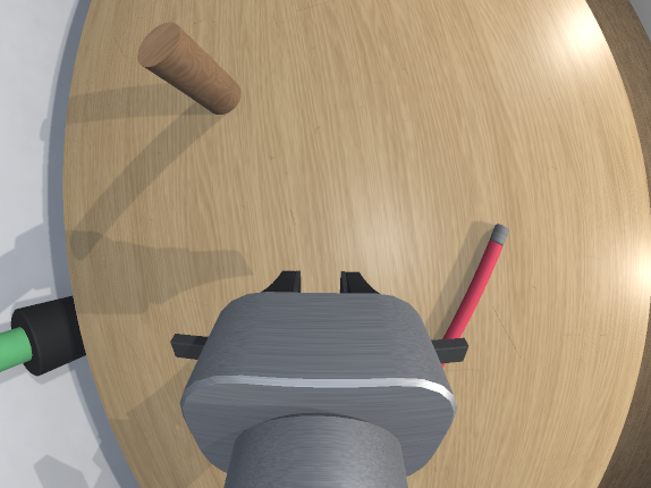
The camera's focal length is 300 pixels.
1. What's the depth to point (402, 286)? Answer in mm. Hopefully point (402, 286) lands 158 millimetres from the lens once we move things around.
182 millimetres.
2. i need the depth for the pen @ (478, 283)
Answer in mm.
It's about 166 millimetres away.
